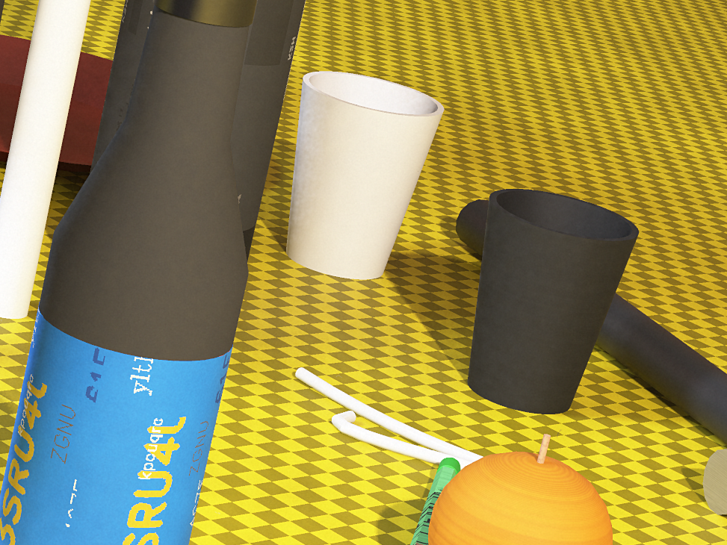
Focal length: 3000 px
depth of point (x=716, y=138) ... 1889 mm
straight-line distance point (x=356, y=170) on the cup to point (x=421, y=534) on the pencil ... 331 mm
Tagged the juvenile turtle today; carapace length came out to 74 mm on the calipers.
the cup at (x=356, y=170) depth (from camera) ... 1392 mm
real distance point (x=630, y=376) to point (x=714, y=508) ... 160 mm
